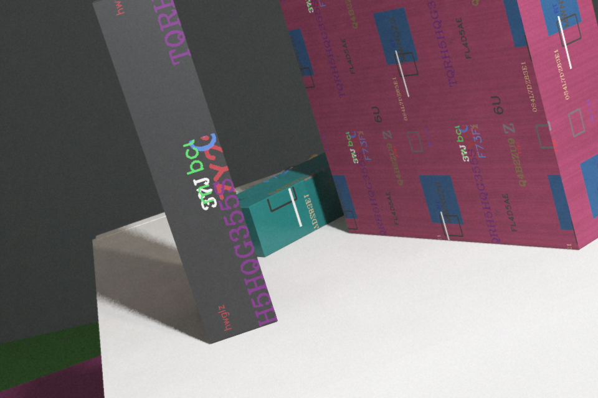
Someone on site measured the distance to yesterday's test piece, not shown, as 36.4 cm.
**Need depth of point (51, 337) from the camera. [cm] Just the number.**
416.4

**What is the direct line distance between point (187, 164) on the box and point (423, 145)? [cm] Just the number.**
14.2

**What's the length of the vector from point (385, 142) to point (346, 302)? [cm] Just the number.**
11.2

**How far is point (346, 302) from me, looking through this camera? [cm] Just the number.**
56.1

